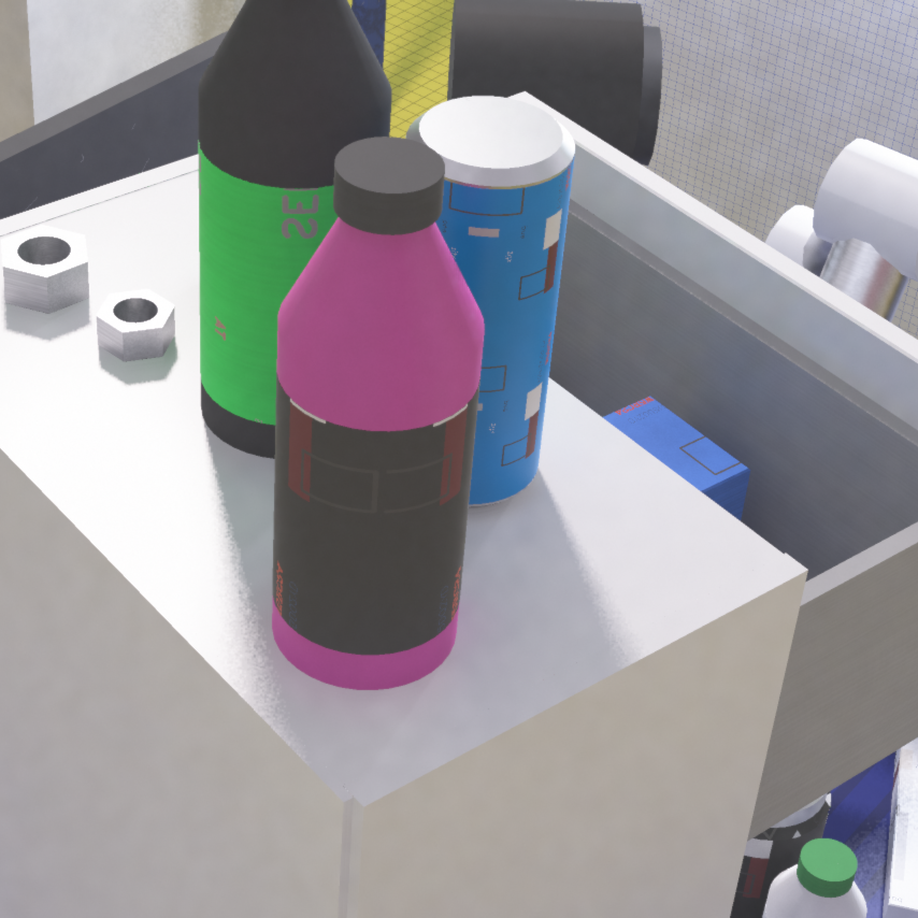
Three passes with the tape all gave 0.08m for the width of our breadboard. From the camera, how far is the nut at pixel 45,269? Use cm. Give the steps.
Actual size: about 3.1 cm
Endpoints: (4, 271), (87, 266)
Size in pixels = sqrt((87 - 4)^2 + (271 - 266)^2) = 83 px
Focal length: about 2140 px
Depth = focal length * actual size / size in pixels = 2140 * 3.1 / 83 = 79.9 cm
